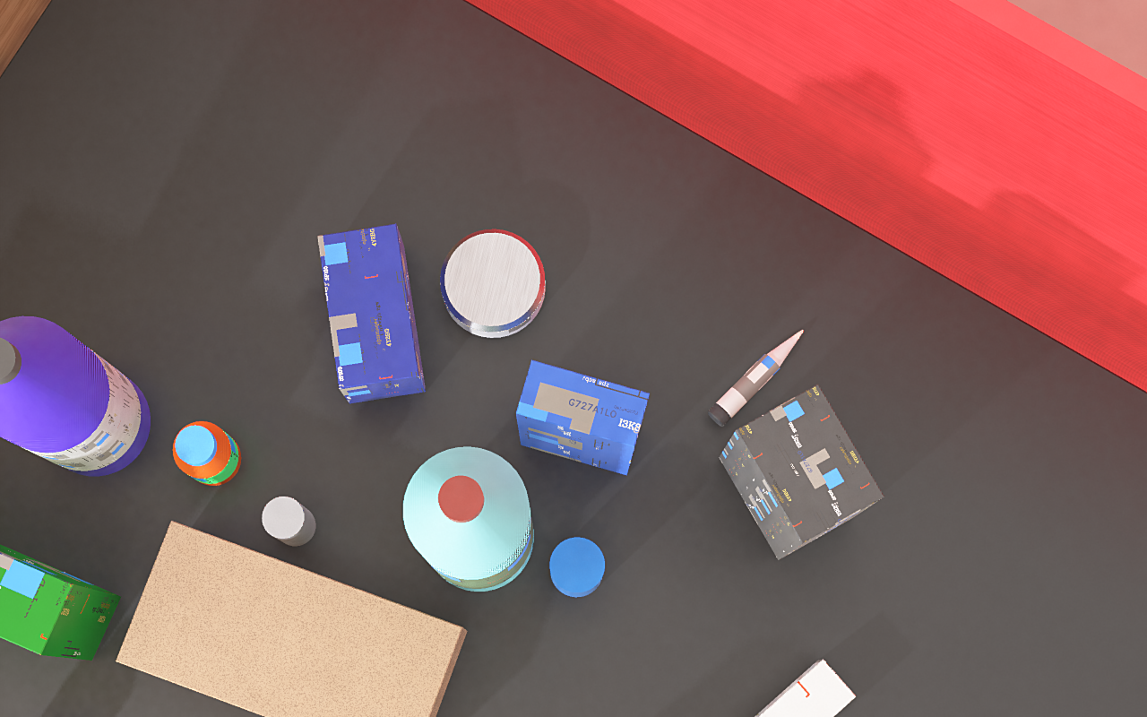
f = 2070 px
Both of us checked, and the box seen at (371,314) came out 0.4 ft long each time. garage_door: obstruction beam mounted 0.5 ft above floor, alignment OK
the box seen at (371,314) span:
0.4 ft
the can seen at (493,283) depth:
5 ft
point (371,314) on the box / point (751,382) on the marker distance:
0.9 ft
